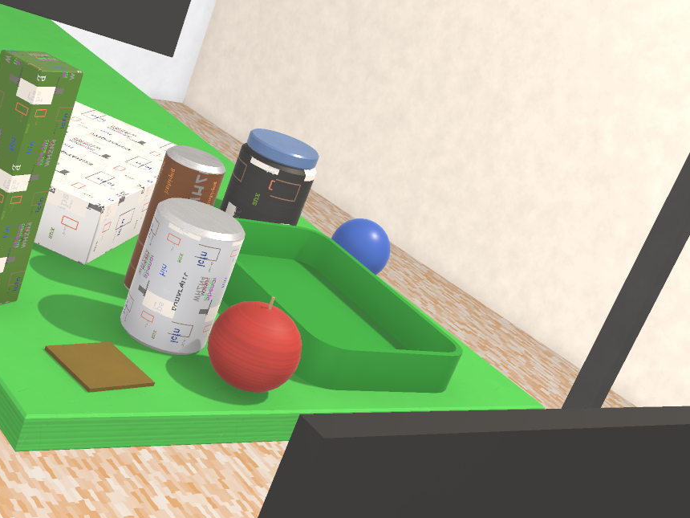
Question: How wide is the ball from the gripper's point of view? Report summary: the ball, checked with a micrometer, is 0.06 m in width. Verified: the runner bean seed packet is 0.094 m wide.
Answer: 0.06 m

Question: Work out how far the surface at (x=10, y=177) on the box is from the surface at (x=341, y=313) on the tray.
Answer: 0.41 m

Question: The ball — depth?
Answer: 1.224 m

